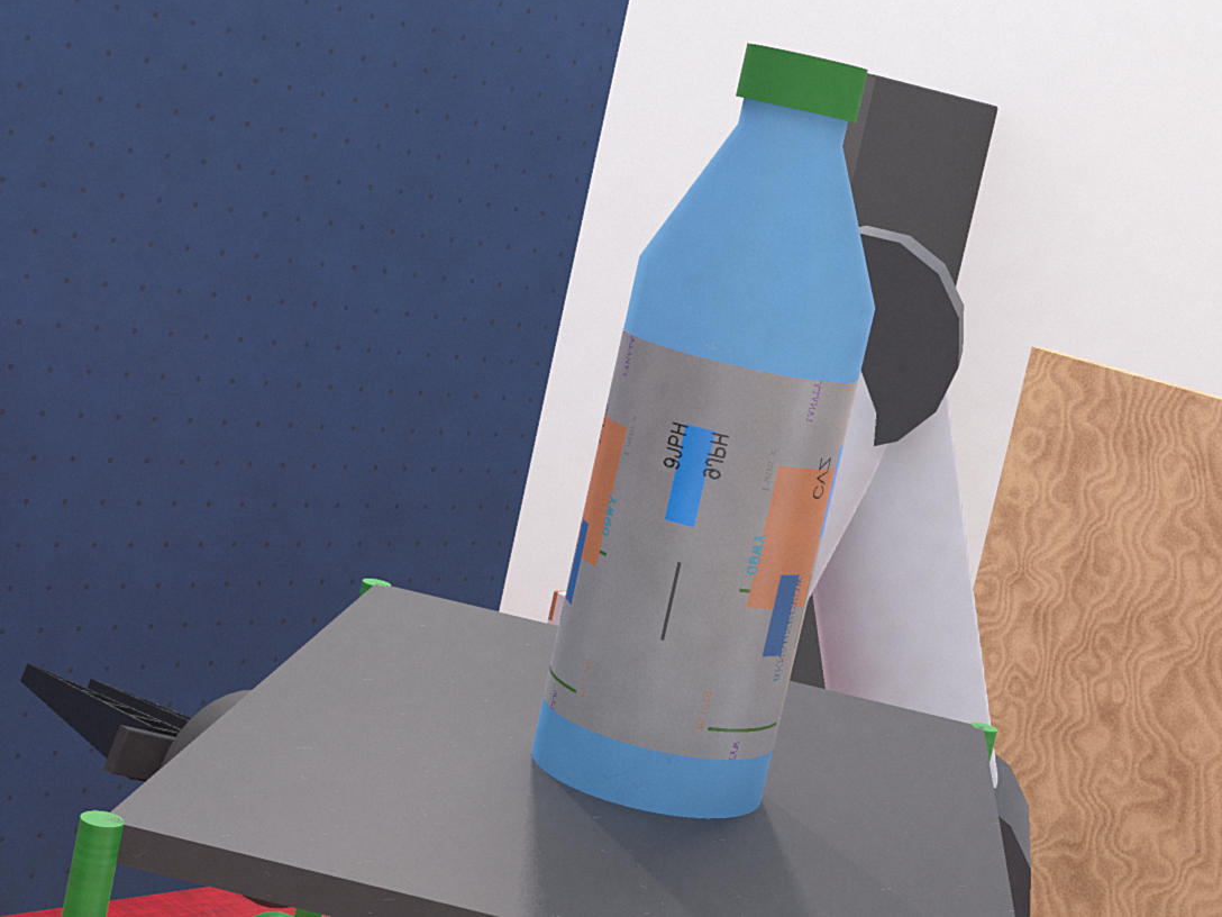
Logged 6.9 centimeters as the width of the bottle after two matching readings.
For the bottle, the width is 6.9 centimeters.
